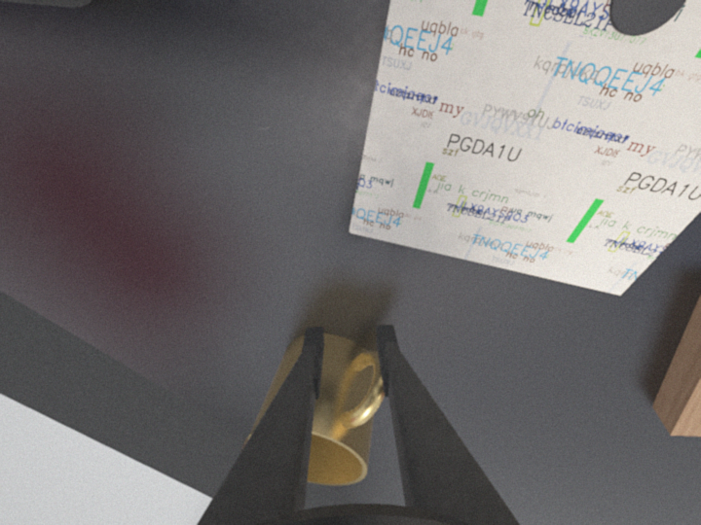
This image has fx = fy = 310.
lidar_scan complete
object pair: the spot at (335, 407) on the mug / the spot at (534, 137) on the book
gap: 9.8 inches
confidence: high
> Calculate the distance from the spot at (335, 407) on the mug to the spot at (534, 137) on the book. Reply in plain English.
It comes to 9.8 inches.
